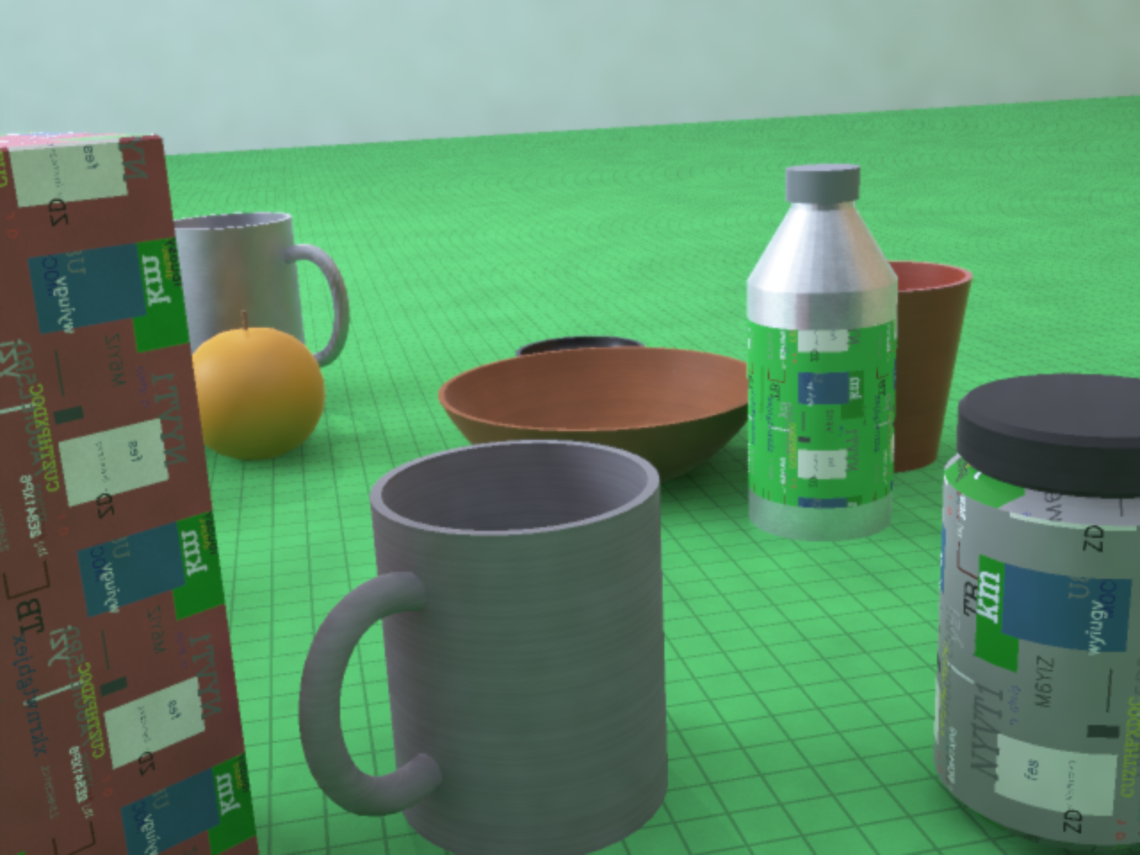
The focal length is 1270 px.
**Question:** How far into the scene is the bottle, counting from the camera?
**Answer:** 51.2 centimeters

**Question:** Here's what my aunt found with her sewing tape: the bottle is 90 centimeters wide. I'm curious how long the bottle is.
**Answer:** 15.5 centimeters

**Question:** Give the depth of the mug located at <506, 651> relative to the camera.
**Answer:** 31.3 centimeters

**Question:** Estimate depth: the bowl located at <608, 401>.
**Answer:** 69.5 centimeters

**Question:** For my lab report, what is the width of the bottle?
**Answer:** That 90 centimeters doesn't fit this picture. I'd estimate 5.9 centimeters.

